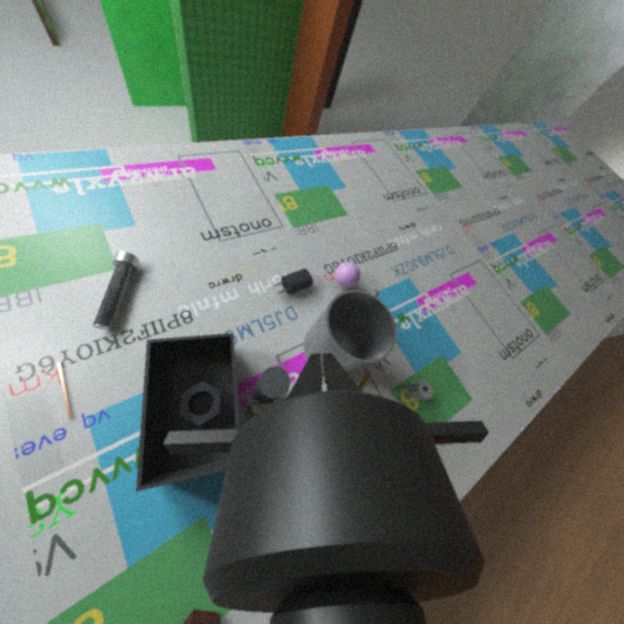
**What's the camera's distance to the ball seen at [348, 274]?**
37.3 cm

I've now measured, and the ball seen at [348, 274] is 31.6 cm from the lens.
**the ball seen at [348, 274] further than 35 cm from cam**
nope

